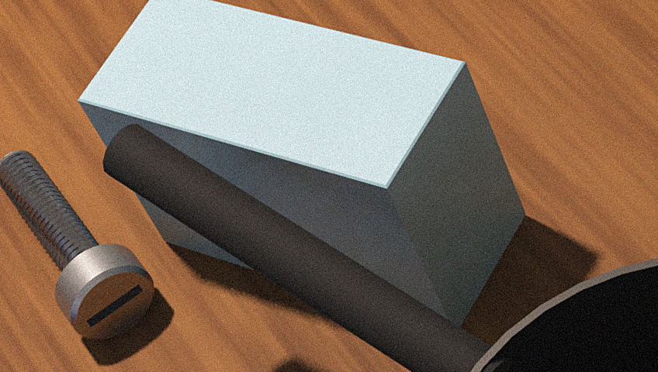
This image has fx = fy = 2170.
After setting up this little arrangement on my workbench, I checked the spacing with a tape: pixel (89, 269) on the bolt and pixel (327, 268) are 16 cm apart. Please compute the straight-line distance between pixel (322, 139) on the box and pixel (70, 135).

21.6 cm

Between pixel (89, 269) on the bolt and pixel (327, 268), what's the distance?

16 cm

